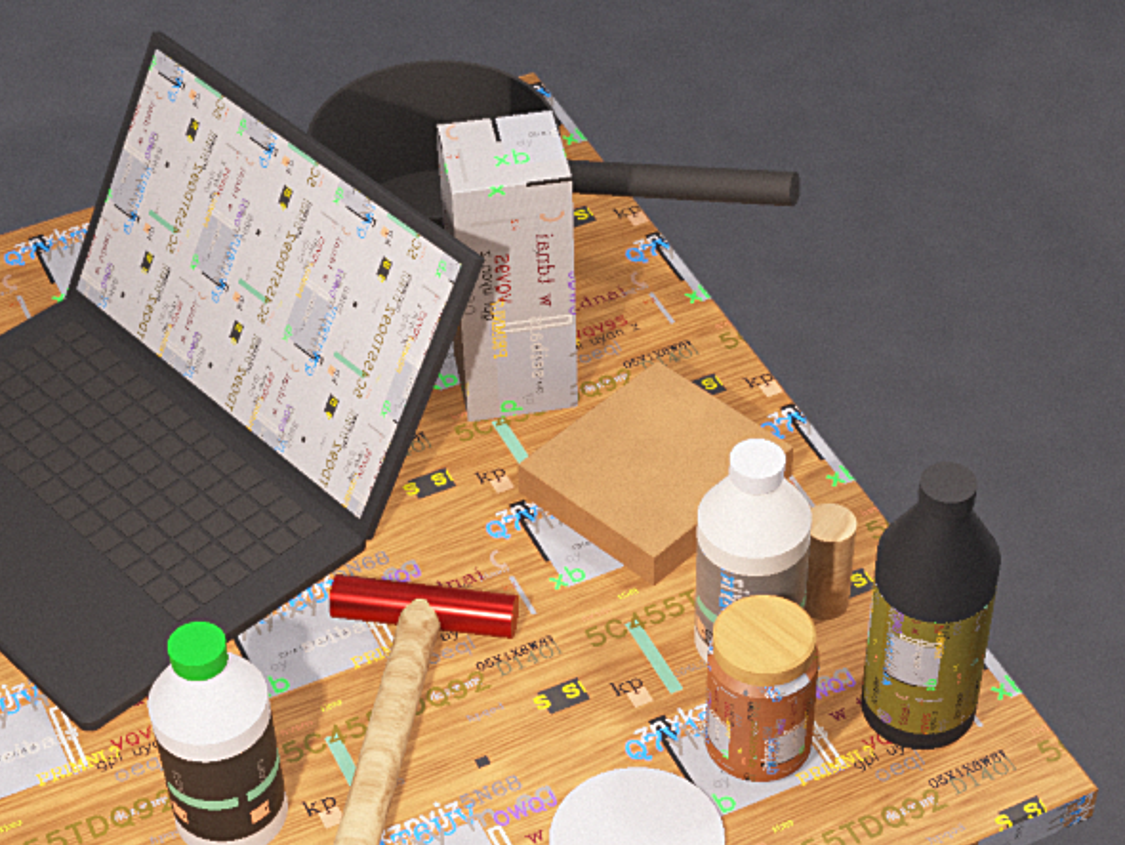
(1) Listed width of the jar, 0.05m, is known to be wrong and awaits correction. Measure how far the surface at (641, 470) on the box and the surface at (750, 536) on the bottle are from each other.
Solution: about 0.17m
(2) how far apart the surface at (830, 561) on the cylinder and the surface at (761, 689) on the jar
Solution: about 0.13m
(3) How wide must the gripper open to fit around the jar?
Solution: about 0.06m
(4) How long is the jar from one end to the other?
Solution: about 0.11m
